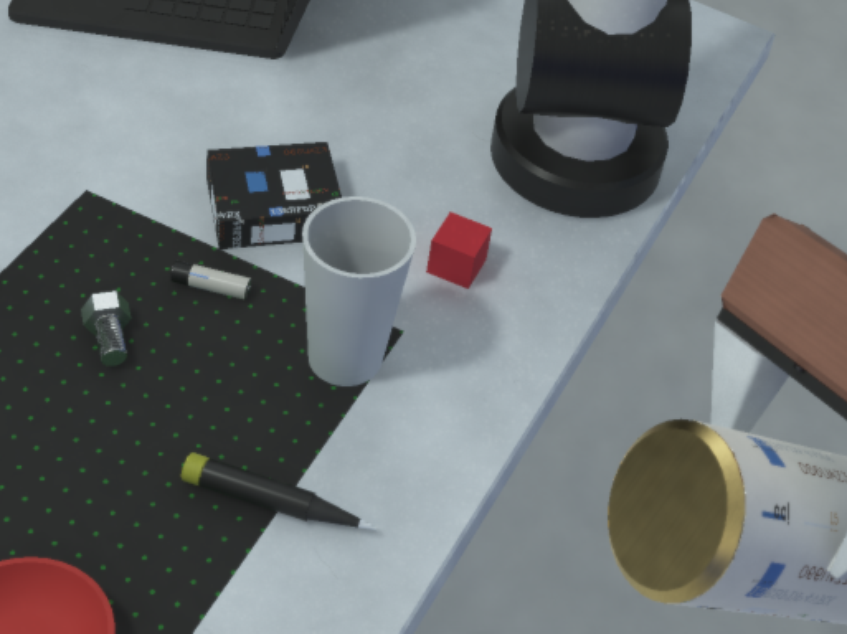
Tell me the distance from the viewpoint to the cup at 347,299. 0.912 m
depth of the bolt 0.957 m
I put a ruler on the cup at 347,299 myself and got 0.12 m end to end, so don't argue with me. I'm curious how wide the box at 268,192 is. 0.086 m
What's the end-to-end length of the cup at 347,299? 0.12 m
